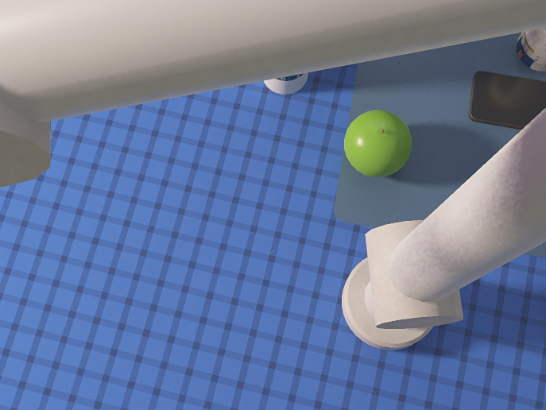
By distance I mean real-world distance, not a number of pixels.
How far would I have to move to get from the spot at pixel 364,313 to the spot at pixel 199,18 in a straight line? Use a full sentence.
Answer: The Euclidean distance from the spot at pixel 364,313 to the spot at pixel 199,18 measures 65.8 cm.
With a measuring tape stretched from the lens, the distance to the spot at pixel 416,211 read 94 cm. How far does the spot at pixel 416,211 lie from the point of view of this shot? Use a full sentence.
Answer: The z-distance from the camera to the spot at pixel 416,211 is 94 cm.
